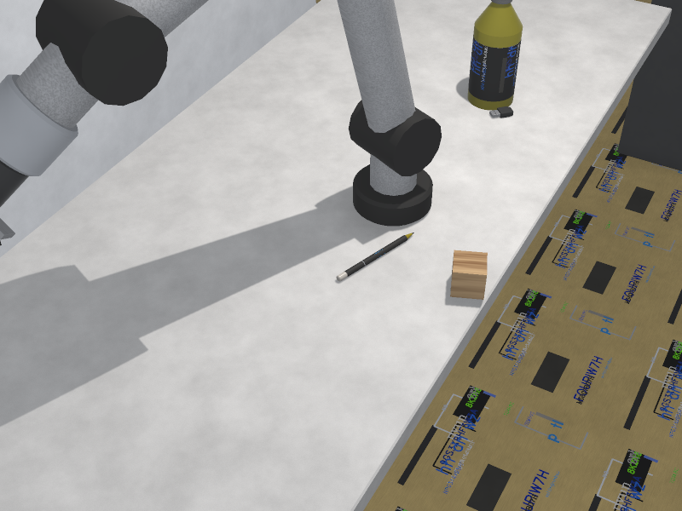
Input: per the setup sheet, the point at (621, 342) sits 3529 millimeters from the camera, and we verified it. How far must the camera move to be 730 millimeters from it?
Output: 2799 millimeters.
